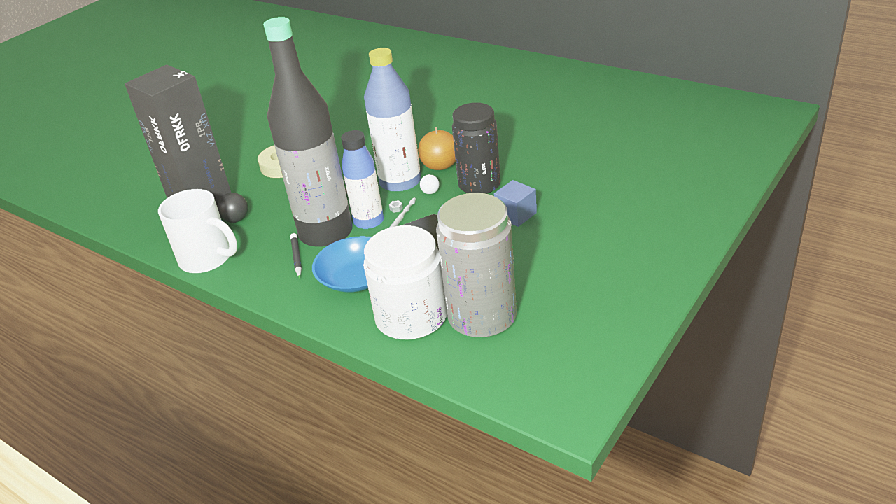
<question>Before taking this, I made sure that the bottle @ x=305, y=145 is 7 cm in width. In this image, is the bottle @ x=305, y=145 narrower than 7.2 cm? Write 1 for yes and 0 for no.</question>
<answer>1</answer>
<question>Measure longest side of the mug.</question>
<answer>10.6 cm</answer>
